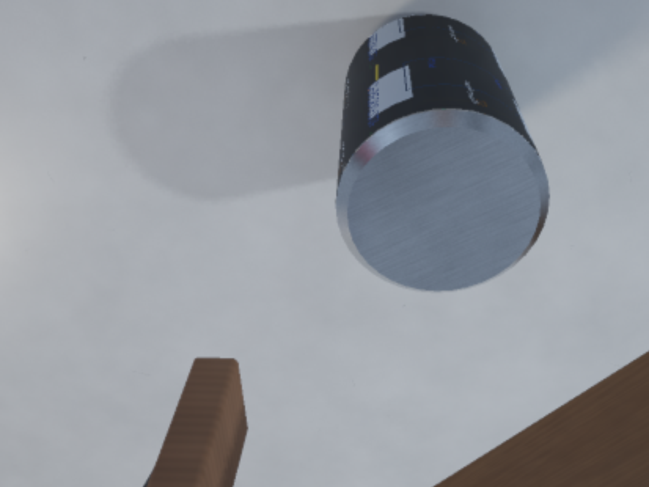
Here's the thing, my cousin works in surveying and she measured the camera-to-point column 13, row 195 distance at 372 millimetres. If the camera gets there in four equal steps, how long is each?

93 millimetres

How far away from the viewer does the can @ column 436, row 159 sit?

223 millimetres

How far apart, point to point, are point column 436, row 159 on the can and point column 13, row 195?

241 millimetres

